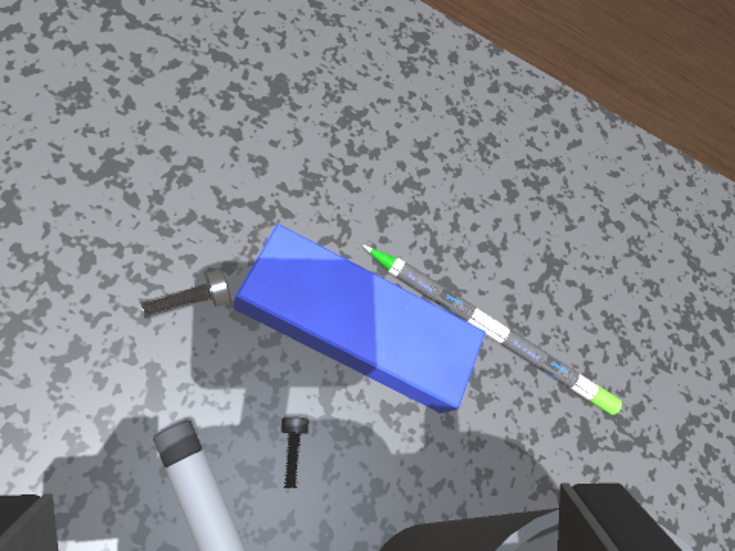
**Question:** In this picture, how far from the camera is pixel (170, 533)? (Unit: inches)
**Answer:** 8.4 inches

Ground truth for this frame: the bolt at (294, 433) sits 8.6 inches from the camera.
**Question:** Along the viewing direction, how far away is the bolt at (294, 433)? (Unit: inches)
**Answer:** 8.6 inches

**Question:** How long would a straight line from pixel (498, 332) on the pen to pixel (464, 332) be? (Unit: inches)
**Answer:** 1.1 inches

